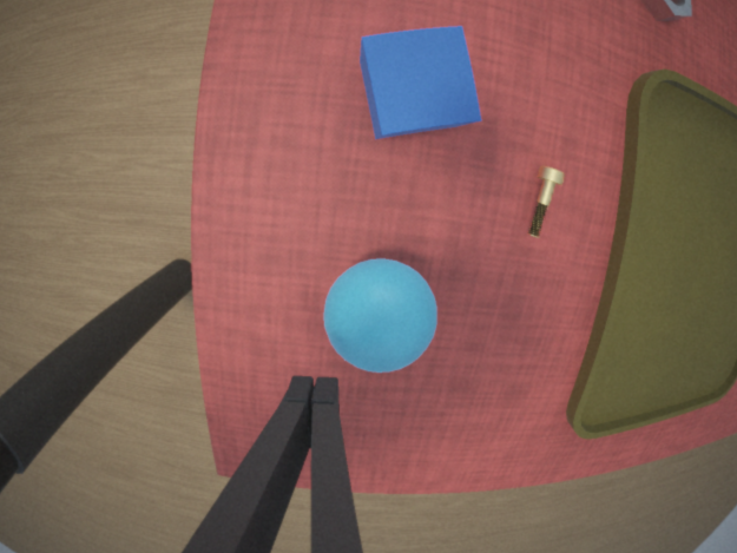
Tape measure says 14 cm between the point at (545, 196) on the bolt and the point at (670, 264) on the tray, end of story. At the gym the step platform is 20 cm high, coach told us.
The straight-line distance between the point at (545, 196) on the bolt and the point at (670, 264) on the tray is 14 cm.
